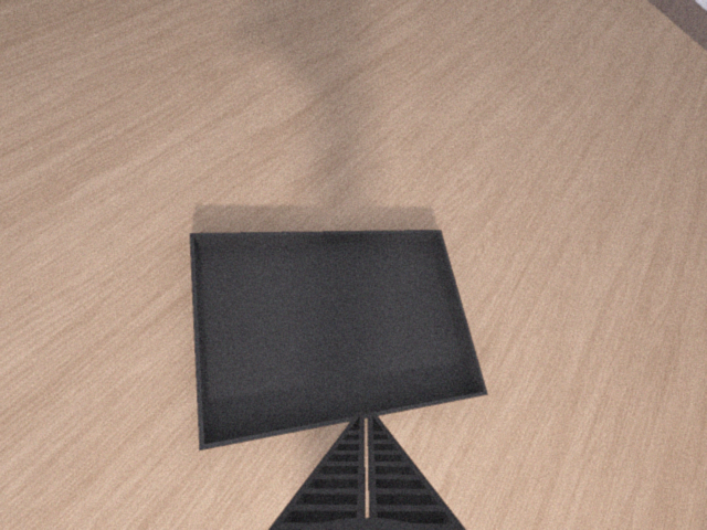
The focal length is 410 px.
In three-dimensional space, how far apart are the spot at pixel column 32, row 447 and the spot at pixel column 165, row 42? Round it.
Estimated: 40 centimetres.
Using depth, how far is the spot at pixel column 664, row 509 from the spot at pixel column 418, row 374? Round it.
Around 30 centimetres, point to point.
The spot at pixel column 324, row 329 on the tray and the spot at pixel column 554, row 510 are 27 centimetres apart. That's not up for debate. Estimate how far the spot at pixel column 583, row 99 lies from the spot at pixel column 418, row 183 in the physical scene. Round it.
I get 40 centimetres.
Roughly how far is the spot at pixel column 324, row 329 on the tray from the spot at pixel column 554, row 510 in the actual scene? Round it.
It comes to 27 centimetres.
